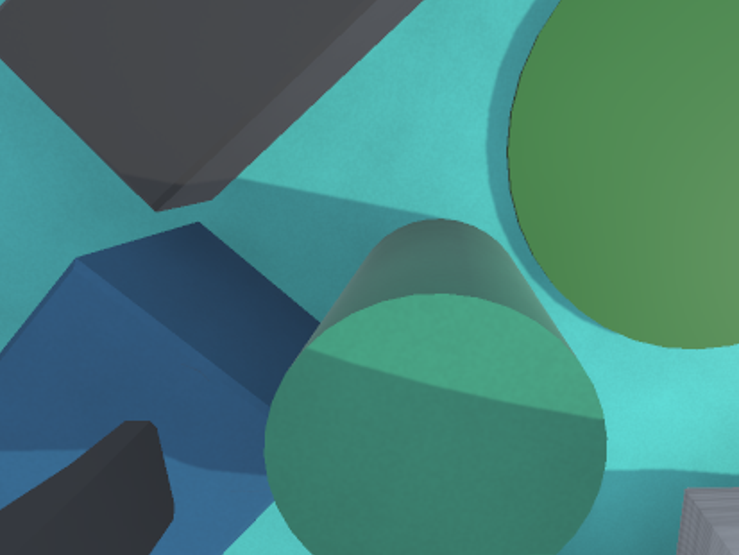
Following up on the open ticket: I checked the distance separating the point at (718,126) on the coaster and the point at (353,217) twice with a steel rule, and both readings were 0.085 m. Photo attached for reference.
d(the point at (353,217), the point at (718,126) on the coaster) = 0.085 m.
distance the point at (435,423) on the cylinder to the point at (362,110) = 0.085 m.
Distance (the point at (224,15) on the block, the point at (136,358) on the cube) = 0.058 m.
